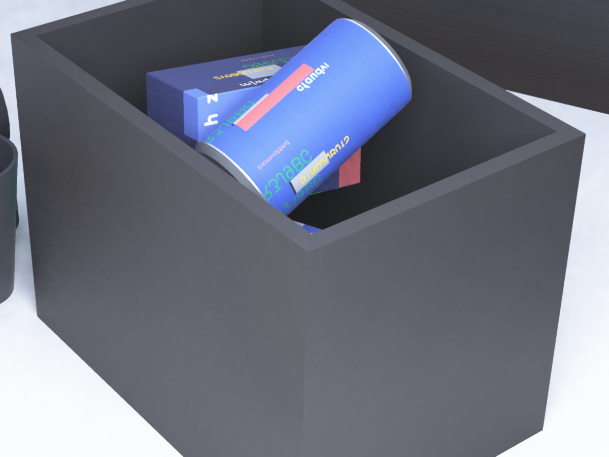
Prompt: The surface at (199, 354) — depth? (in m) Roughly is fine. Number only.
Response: 0.87

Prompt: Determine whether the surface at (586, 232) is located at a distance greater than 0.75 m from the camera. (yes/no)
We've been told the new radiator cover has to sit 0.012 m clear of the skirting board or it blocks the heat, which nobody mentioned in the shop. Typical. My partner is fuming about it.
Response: yes

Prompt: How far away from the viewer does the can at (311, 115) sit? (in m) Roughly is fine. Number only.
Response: 0.84

